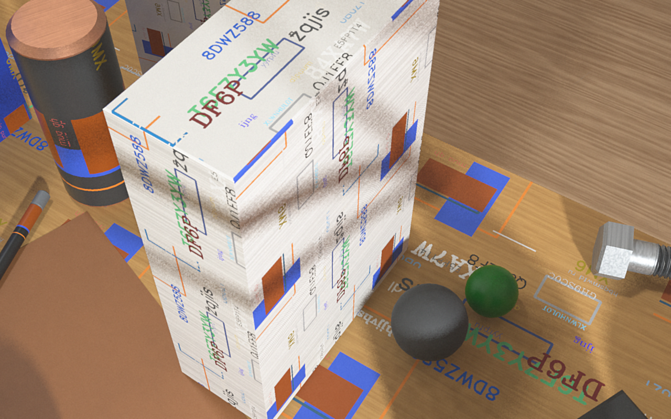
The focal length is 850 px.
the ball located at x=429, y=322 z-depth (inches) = 18
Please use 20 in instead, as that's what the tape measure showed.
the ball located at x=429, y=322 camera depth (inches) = 20
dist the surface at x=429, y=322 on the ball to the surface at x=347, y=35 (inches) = 8
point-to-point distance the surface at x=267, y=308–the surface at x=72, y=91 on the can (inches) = 8
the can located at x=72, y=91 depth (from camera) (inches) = 20
